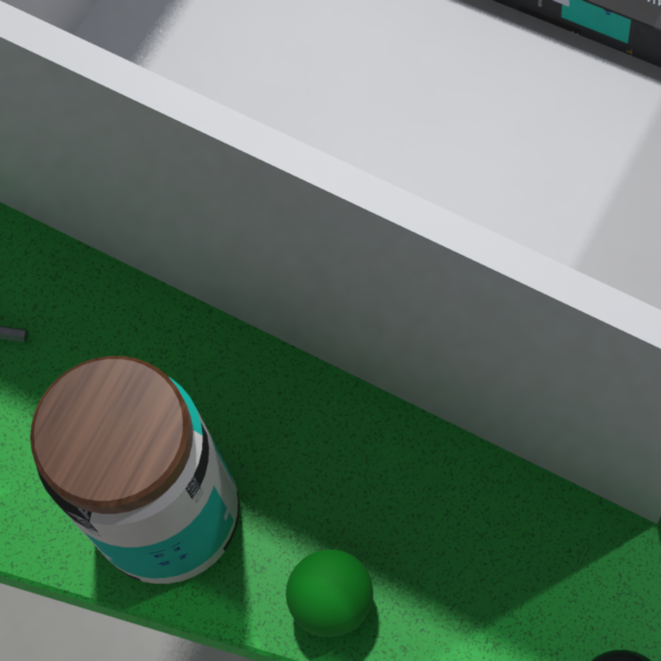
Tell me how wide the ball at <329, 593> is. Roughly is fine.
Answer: 4 centimetres
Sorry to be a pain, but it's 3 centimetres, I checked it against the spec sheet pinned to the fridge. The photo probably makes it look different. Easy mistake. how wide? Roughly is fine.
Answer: 3 centimetres
